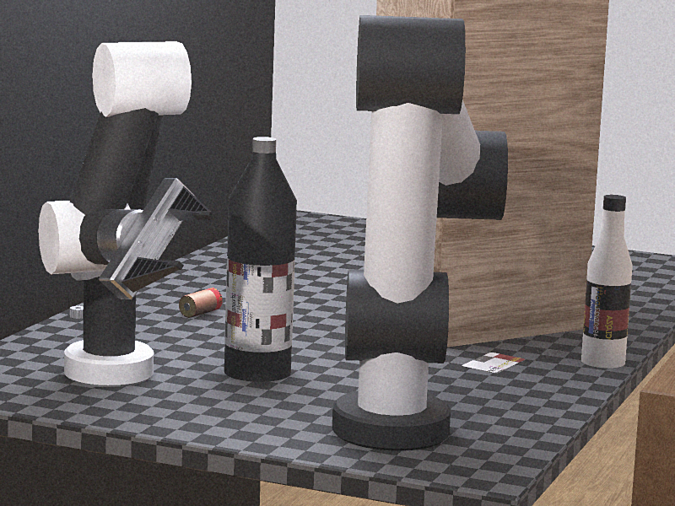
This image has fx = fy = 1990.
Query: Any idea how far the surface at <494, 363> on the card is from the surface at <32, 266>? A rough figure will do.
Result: 0.7 metres
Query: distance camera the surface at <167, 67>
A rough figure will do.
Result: 2.4 metres
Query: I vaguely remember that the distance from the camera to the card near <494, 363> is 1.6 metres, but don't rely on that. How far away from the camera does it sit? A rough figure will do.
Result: 2.7 metres
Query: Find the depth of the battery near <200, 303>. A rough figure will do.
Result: 2.9 metres
